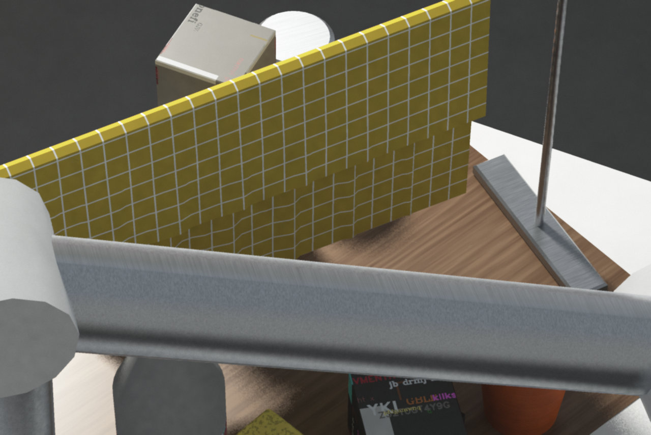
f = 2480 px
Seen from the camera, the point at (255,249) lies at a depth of 1.9 m.
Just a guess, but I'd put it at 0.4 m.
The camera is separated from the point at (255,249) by 1.9 m.
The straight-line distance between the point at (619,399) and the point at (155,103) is 1.5 m.
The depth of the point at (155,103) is 3.3 m.
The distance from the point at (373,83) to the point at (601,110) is 1.5 m.
